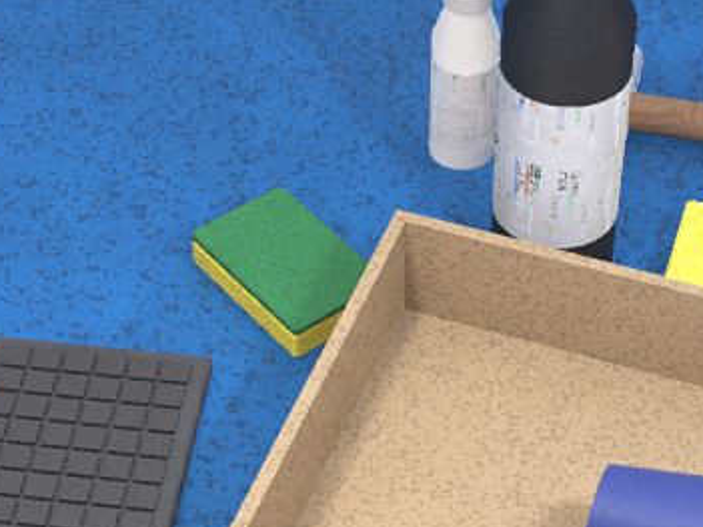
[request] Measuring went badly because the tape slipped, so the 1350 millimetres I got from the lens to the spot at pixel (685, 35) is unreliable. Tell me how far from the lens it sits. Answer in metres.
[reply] 1.59 metres.
